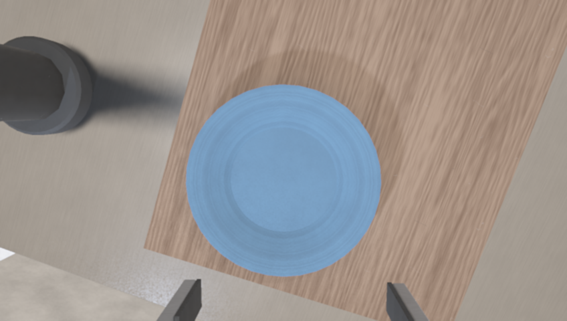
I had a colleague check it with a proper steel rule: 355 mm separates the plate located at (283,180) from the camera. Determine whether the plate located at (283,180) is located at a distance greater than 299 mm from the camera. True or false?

True.

